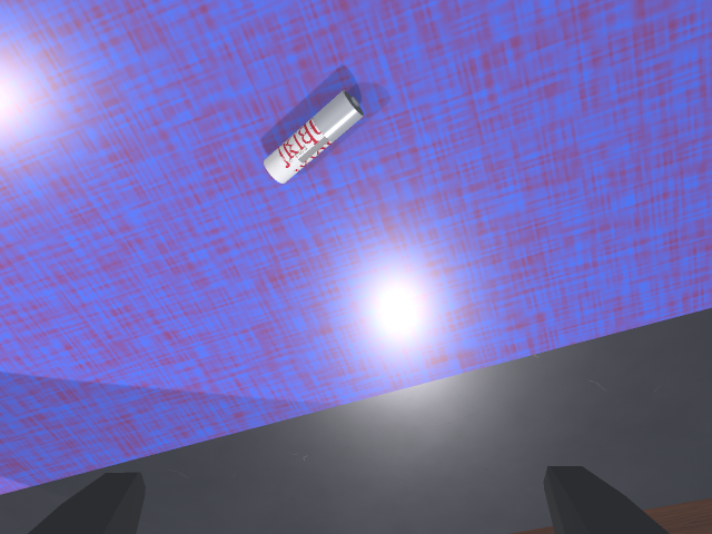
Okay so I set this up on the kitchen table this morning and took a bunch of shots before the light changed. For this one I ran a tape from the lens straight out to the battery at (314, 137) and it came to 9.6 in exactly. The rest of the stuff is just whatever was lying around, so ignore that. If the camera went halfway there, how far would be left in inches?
4.8
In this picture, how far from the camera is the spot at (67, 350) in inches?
12.7
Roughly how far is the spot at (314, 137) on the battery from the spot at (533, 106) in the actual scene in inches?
4
